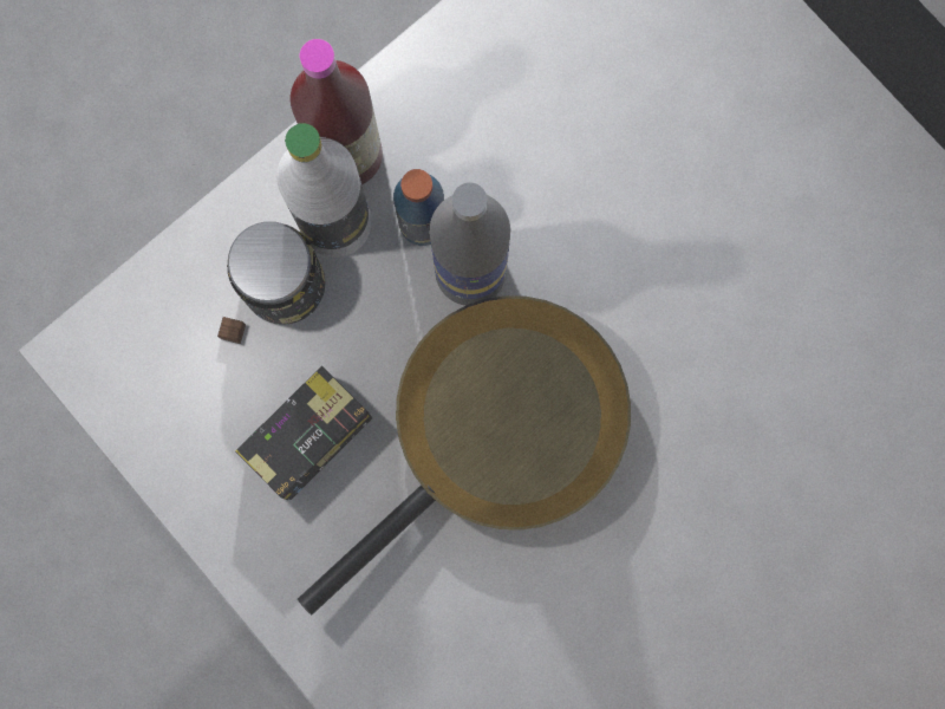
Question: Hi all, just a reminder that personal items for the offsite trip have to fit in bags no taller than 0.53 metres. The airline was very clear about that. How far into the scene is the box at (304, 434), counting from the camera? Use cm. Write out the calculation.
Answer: Real size ≈ 12.0 cm
Edges: (261, 477), (347, 391)
Size in the image = sqrt((347 - 261)^2 + (477 - 391)^2) = 122 px
Focal length ≈ 1420 px
Distance = focal length * real size / size in the image = 1420 * 12.0 / 122 = 139.7 cm
